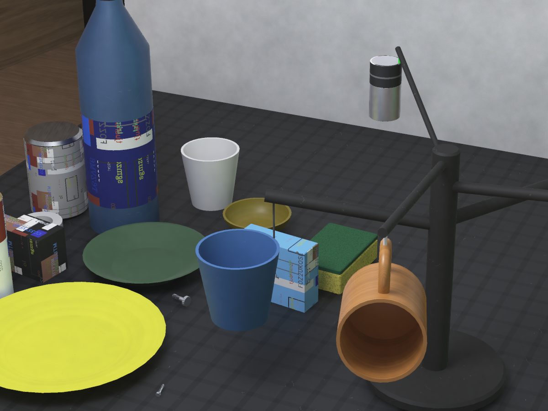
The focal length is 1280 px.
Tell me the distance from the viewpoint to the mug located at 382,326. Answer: 113 cm
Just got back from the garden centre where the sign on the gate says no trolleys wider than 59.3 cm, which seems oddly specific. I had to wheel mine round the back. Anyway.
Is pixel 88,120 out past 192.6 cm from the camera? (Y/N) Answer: N
